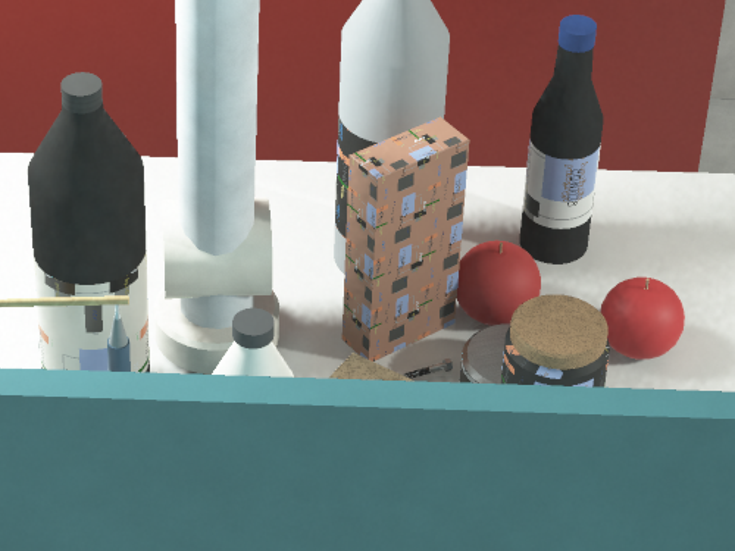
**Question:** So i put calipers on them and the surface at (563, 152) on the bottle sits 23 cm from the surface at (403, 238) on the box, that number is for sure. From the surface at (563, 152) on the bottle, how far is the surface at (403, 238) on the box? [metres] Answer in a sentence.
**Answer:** The direct distance between the surface at (563, 152) on the bottle and the surface at (403, 238) on the box works out to 0.23 meters.

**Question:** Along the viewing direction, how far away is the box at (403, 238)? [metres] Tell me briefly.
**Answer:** The scene depth at the box at (403, 238) is 2.34 meters.

